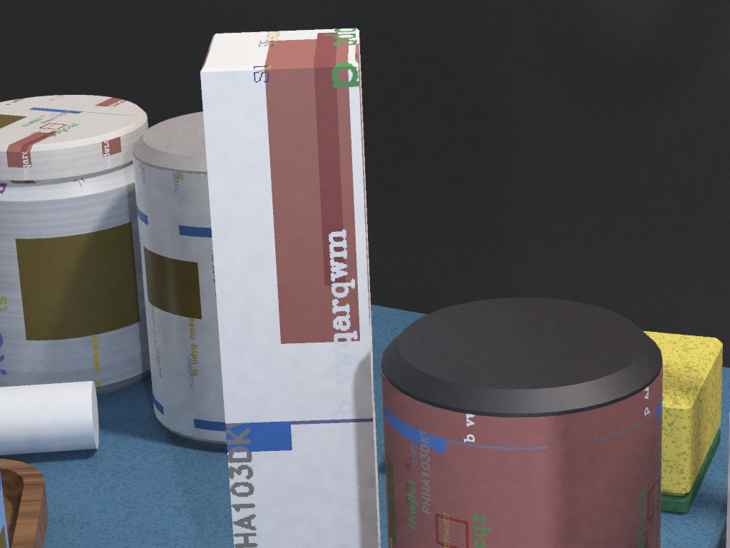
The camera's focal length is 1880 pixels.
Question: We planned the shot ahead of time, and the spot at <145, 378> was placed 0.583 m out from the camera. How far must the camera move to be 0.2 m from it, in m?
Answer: 0.383 m

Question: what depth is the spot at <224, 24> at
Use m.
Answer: 0.762 m

